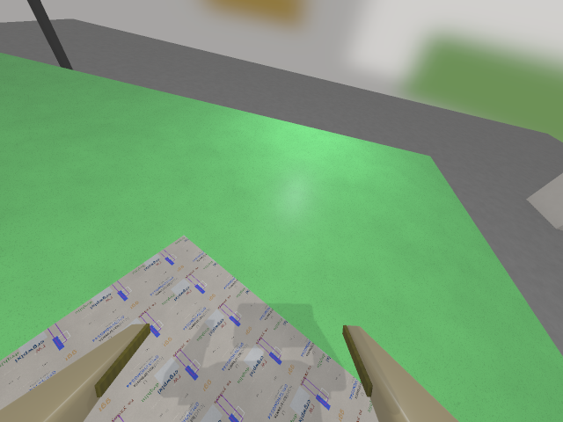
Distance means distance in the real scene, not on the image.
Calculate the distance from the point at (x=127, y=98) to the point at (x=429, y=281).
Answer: roughly 73.7 centimeters
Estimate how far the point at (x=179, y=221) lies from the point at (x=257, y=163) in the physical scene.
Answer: roughly 19.2 centimeters
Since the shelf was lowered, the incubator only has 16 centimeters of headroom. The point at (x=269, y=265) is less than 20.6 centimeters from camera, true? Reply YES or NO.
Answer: NO
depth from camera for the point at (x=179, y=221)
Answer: roughly 29.3 centimeters
